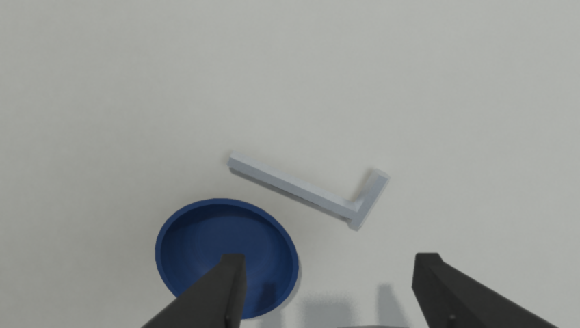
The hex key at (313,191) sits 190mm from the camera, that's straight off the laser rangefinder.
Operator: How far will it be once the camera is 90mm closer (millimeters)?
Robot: 100mm
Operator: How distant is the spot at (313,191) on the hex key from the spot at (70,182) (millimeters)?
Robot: about 135mm
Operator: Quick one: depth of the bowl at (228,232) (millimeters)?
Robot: about 207mm
